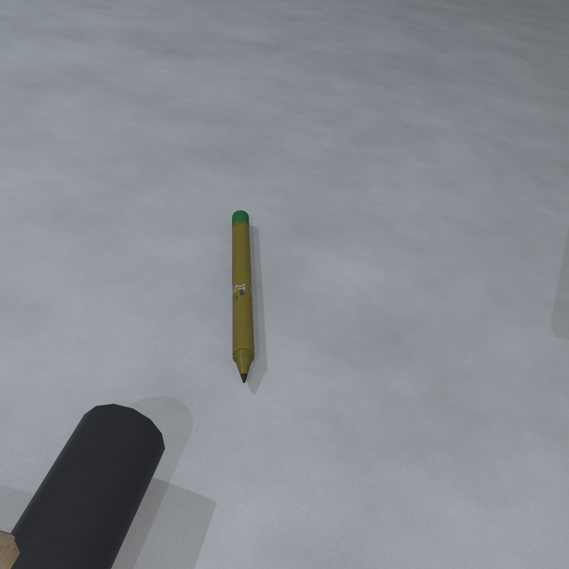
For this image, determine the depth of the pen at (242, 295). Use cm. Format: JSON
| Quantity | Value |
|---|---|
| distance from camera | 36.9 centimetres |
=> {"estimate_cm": 36.9}
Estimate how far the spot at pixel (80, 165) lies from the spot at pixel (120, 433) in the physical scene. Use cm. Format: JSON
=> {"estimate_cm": 28.3}
